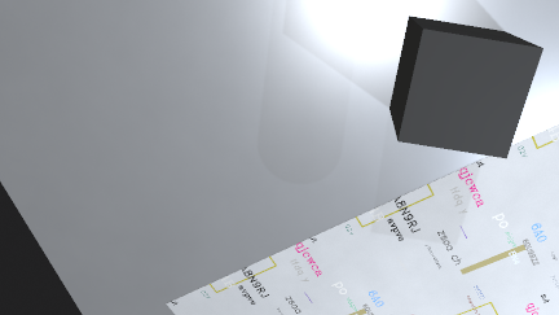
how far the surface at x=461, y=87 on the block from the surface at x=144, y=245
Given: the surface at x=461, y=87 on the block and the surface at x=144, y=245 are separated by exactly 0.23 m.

0.23 m.

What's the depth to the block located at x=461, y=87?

0.186 m.

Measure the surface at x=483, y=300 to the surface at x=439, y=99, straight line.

0.173 m.

